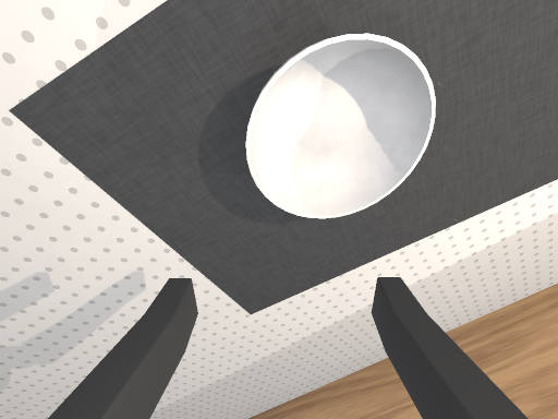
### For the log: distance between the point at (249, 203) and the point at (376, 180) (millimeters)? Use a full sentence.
A straight line from the point at (249, 203) to the point at (376, 180) would be 119 millimeters long.

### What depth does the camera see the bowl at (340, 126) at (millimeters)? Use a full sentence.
The bowl at (340, 126) has a depth from the camera of 240 millimeters.

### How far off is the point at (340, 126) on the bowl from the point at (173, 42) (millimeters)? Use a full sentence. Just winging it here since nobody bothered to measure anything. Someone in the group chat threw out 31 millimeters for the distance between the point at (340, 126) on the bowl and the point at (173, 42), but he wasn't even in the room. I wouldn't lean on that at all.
From the point at (340, 126) on the bowl to the point at (173, 42) it is 137 millimeters.

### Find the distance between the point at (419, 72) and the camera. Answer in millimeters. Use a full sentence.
The camera sees the point at (419, 72) at a depth of 185 millimeters.

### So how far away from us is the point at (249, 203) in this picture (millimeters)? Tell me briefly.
The point at (249, 203) sits 279 millimeters from the camera.

